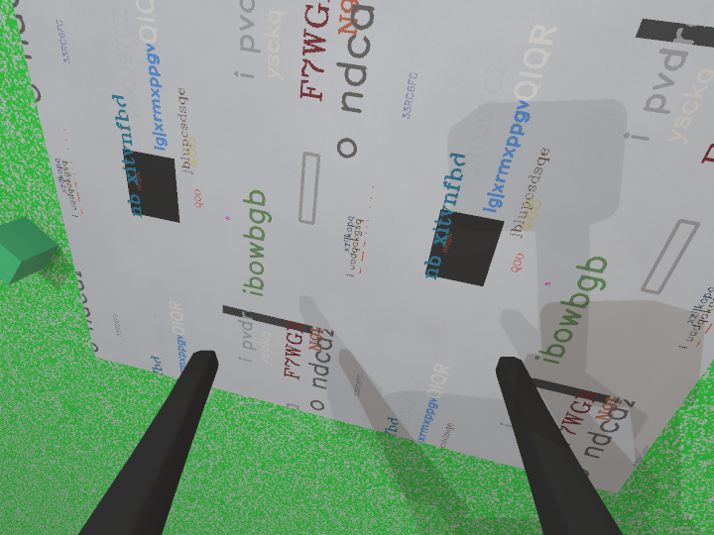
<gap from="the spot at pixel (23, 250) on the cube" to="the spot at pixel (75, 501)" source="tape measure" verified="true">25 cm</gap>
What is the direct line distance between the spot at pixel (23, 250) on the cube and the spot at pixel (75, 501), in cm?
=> It's 25 cm, as stated.
